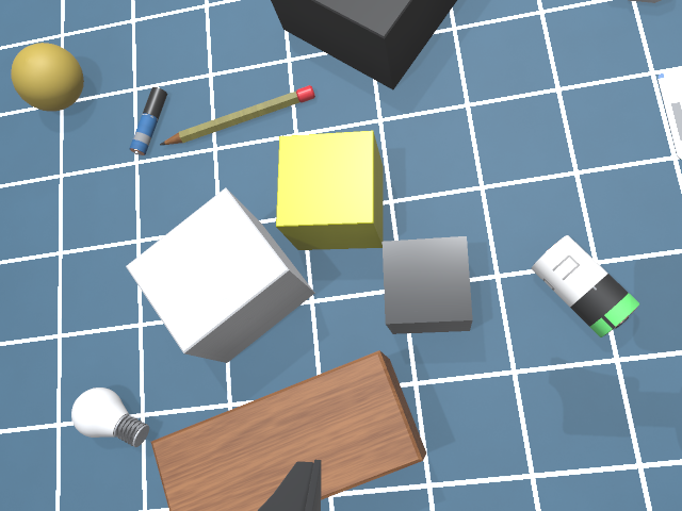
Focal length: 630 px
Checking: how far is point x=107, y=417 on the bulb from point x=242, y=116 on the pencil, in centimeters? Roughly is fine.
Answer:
19 centimeters.
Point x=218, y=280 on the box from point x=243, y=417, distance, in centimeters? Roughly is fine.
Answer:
7 centimeters.
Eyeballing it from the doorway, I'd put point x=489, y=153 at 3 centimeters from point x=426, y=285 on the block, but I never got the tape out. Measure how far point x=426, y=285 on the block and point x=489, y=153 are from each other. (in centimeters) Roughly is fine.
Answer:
10 centimeters.
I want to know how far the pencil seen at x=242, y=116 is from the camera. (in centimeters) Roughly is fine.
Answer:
39 centimeters.
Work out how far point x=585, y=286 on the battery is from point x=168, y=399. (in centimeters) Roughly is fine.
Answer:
24 centimeters.
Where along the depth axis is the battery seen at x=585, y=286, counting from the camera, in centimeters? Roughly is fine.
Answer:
32 centimeters.
